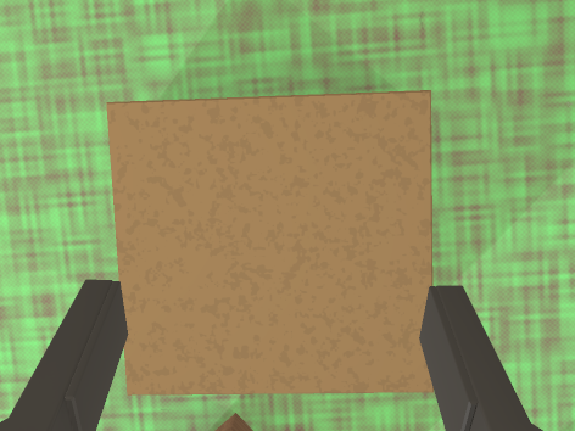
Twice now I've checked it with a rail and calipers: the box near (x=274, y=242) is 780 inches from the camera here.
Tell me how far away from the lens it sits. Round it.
Roughly 9 inches. The 780 inches figure must have the wrong number or unit.
